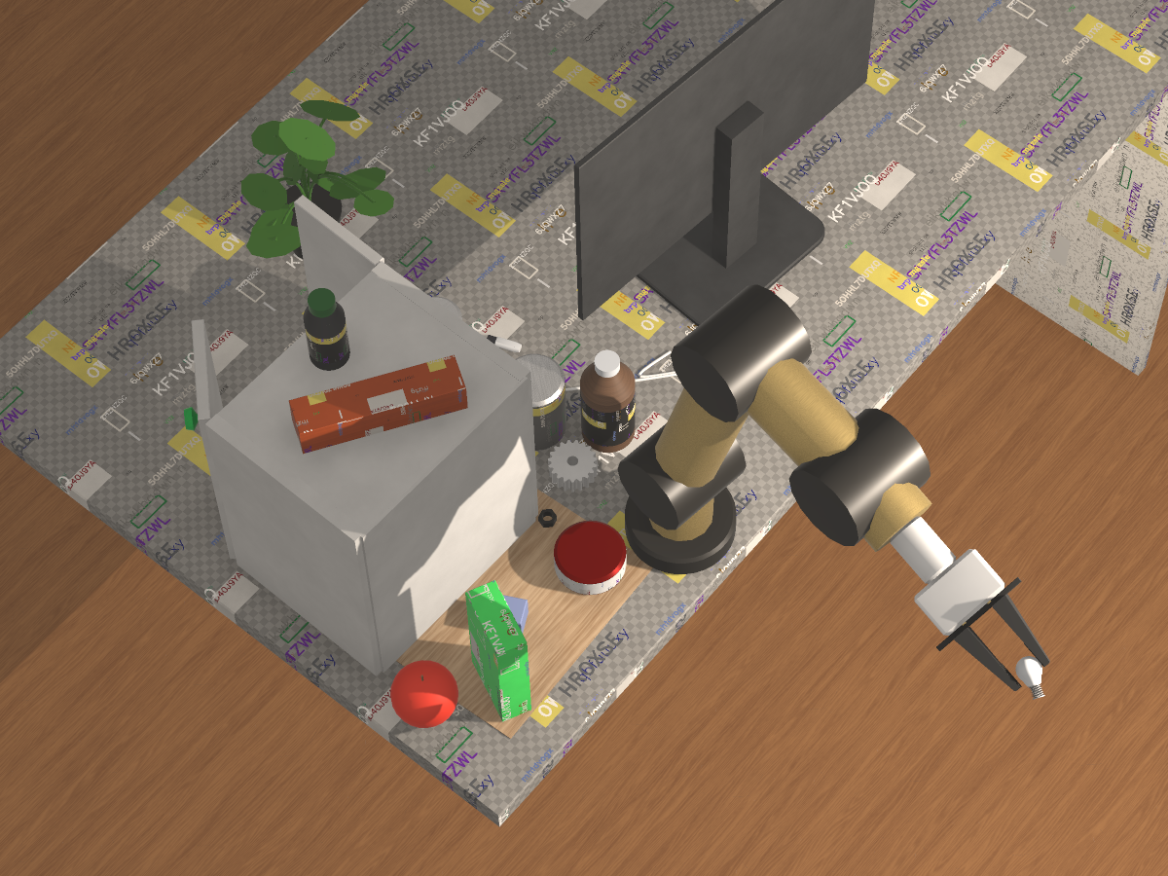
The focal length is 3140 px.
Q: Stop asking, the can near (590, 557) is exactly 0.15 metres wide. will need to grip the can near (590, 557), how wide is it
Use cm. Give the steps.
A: True size ≈ 15.0 cm (given)
There's nothing to calculate: the width is 15.0 cm.
